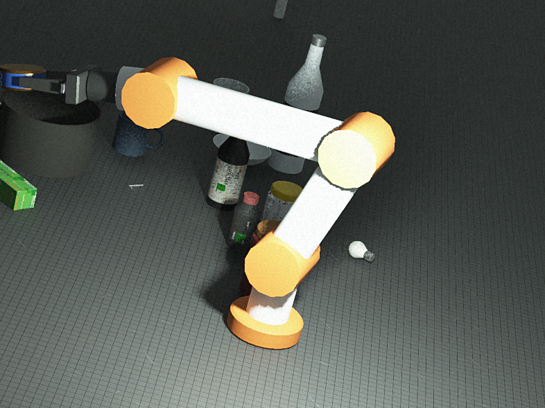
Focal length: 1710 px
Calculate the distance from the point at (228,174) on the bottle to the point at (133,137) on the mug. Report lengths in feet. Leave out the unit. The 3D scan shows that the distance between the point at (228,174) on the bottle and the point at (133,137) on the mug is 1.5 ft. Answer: 1.5
